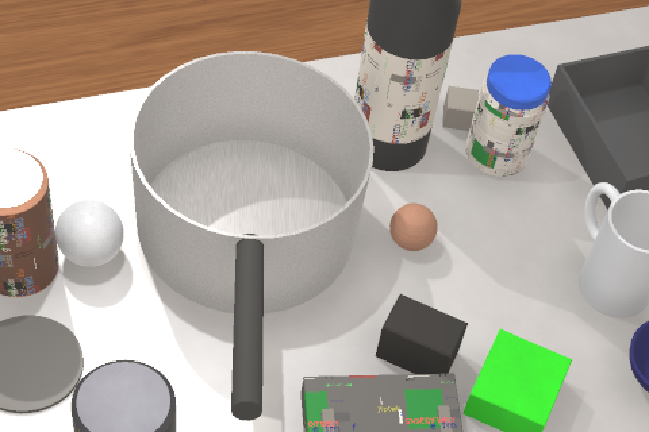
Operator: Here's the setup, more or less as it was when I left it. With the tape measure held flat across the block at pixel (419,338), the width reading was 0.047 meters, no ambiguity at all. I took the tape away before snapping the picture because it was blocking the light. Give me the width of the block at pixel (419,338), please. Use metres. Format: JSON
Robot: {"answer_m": 0.047}
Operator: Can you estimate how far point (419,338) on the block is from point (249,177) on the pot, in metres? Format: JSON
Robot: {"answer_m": 0.178}
